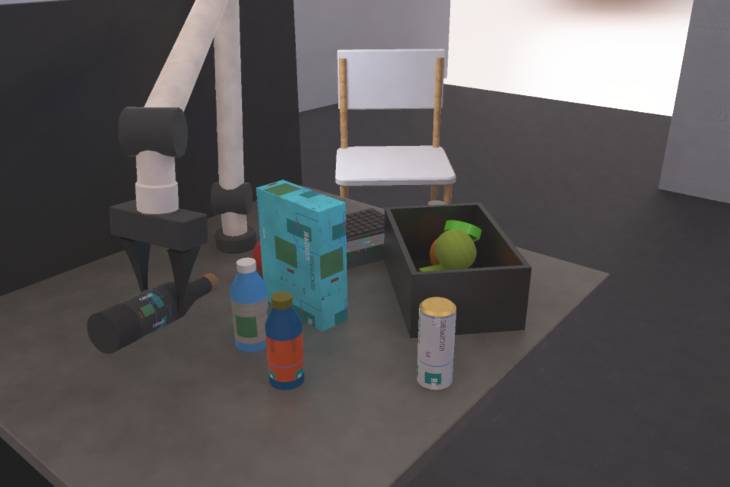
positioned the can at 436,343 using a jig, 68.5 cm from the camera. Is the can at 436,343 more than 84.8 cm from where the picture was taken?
Nope
